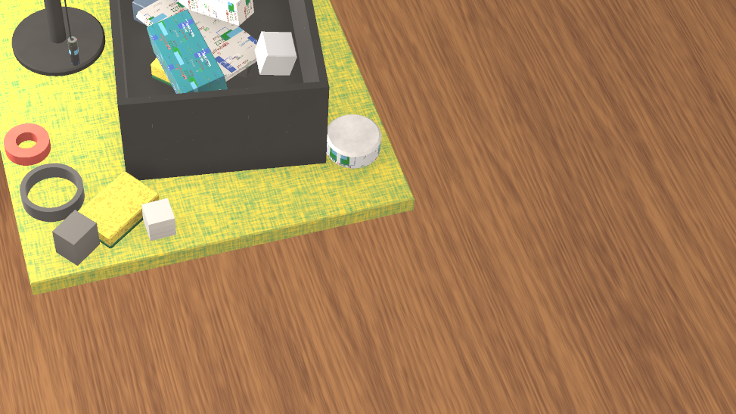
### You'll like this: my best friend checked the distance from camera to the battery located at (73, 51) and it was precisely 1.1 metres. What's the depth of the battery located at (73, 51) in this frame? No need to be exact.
1.1 metres.

